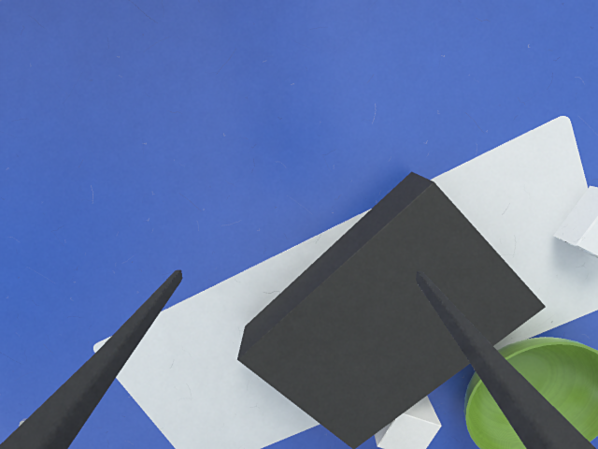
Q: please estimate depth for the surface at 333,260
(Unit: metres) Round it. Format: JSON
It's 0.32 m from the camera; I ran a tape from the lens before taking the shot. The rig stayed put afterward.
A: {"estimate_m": 0.32}
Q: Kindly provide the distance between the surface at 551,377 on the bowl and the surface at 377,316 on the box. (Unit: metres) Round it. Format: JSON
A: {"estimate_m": 0.26}
